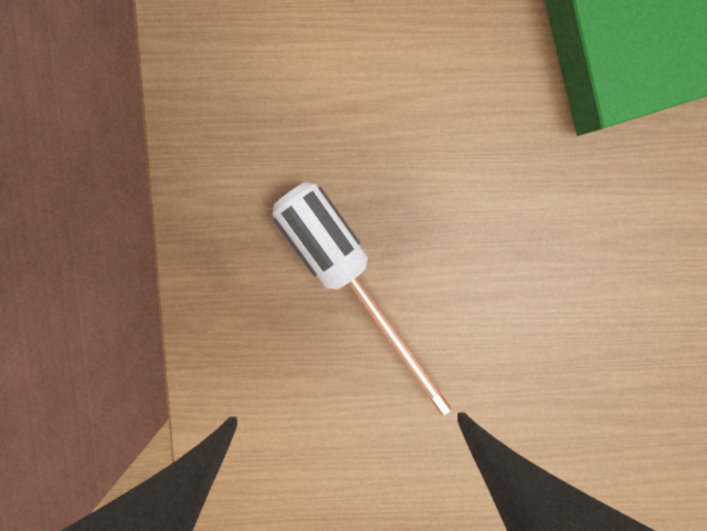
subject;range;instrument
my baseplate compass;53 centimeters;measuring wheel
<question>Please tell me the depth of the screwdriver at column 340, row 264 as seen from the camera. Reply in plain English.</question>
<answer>The camera is separated from the screwdriver at column 340, row 264 by 19.1 centimeters.</answer>
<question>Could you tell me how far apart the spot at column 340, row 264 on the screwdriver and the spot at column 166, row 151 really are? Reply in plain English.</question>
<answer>Going straight from the spot at column 340, row 264 on the screwdriver to the spot at column 166, row 151 covers 9.5 centimeters.</answer>
